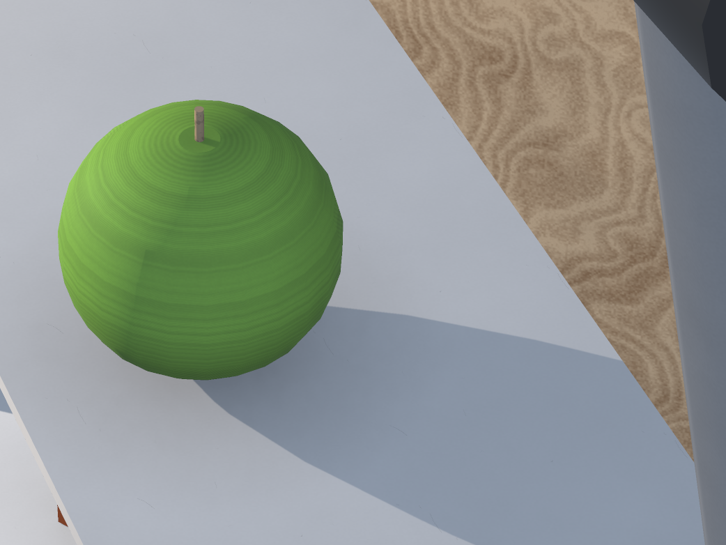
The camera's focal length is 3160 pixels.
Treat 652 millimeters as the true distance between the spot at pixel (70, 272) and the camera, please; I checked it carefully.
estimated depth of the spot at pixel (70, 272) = 652 millimeters
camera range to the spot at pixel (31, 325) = 683 millimeters
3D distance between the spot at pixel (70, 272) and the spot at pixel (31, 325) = 35 millimeters
